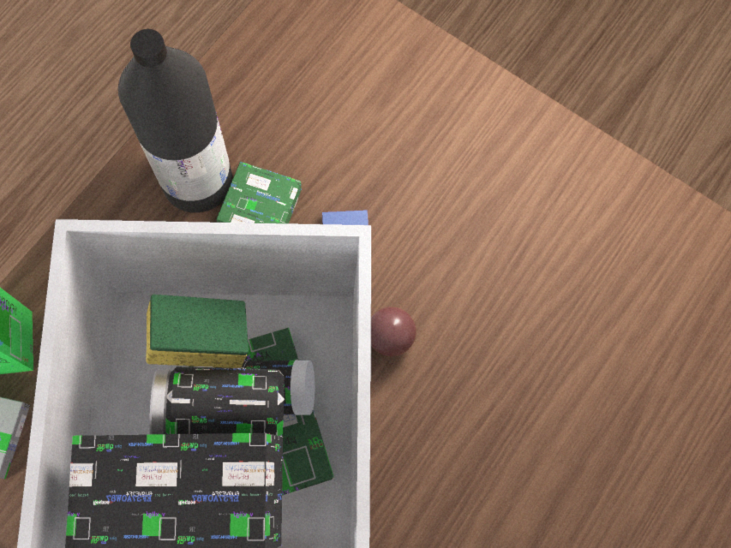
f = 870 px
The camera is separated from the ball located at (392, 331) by 97.1 centimeters.
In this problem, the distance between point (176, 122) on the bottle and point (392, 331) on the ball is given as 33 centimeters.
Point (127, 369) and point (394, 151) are 42.4 centimeters apart.
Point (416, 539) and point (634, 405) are 29.9 centimeters apart.
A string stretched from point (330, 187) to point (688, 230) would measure 44.8 centimeters.
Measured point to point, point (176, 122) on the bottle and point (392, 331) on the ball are 33 centimeters apart.
